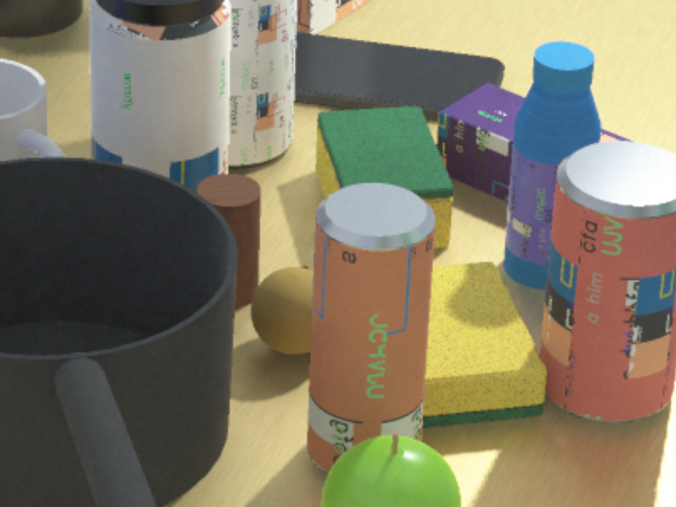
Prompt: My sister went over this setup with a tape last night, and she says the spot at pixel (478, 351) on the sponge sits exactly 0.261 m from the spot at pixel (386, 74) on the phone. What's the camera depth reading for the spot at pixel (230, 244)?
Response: roughly 1.033 m

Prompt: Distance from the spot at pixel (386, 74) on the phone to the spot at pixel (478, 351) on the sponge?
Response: 0.261 m

